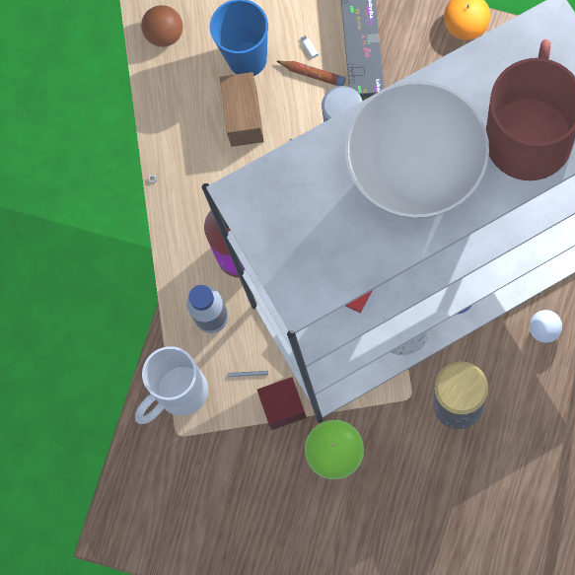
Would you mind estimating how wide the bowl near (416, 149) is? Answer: 0.14 m.
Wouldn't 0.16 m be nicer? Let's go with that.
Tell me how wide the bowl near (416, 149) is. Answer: 0.14 m.
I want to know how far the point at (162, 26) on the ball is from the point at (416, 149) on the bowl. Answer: 0.66 m.
